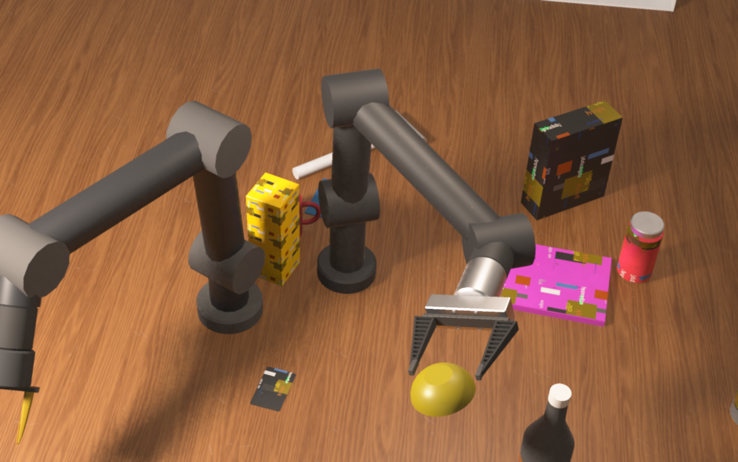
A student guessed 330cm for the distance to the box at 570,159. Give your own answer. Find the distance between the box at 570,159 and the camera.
Approx. 224cm

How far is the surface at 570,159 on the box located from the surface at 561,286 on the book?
Approx. 25cm

